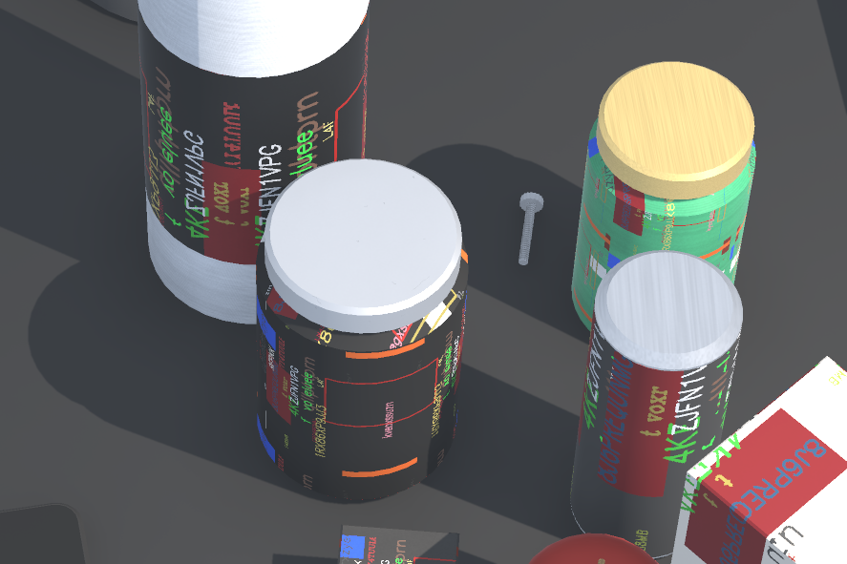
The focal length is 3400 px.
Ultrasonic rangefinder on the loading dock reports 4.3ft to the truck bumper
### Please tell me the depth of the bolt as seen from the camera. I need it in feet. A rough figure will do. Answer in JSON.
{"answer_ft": 5}

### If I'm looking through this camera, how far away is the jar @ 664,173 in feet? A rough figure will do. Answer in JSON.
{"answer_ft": 4}

